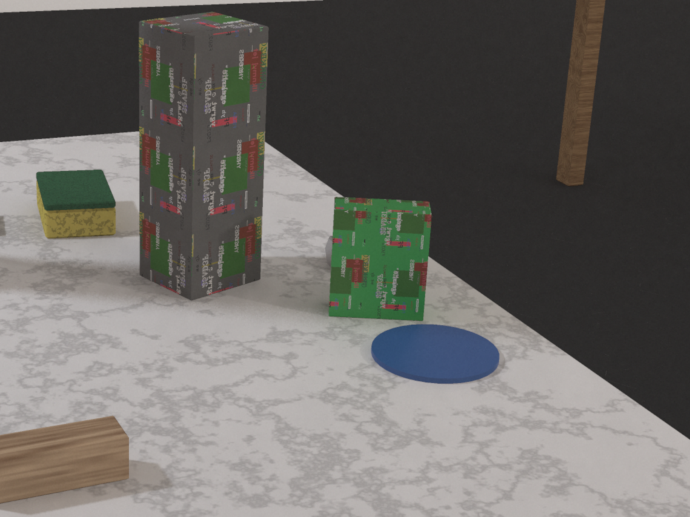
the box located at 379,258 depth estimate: 999 mm
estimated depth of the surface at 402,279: 1005 mm
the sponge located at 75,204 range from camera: 1131 mm
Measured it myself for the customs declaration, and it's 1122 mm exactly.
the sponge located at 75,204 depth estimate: 1122 mm
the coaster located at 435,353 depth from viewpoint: 948 mm
